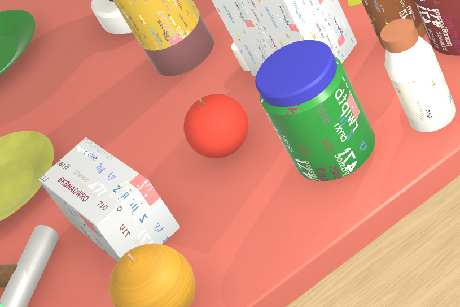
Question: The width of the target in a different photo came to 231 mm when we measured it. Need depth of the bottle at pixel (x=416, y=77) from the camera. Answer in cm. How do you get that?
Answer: Real size ≈ 4.3 cm
Edges: (393, 84), (439, 65)
Apparent size = √((439 − 393)² + (84 − 65)²) = 50 px
Focal length ≈ 1110 px
Depth = focal length × real size / apparent size = 1110 × 4.3 / 50 = 95.5 cm
